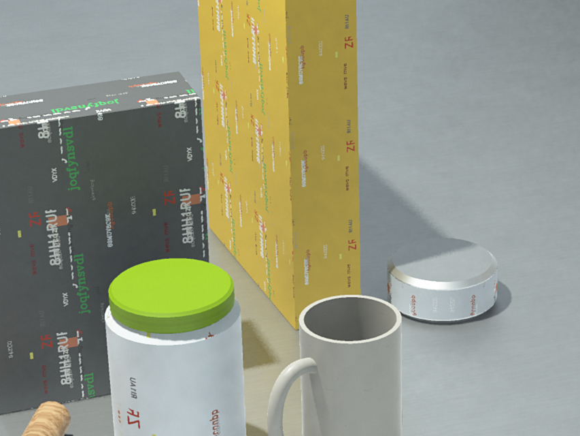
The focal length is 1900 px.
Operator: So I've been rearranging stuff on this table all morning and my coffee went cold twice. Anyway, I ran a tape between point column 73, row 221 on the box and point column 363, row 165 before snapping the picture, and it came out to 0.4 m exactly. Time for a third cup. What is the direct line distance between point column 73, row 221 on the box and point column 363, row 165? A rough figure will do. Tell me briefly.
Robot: Straight line: 0.4 m.
